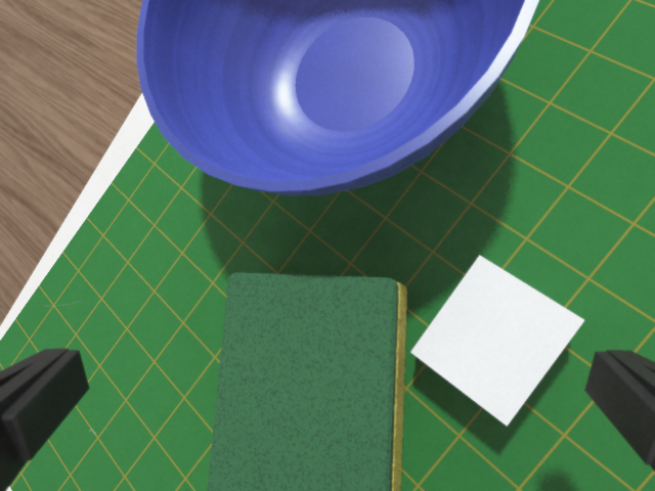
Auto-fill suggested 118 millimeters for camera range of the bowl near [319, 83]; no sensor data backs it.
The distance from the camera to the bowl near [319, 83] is 169 millimeters.
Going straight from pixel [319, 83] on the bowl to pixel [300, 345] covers 107 millimeters.
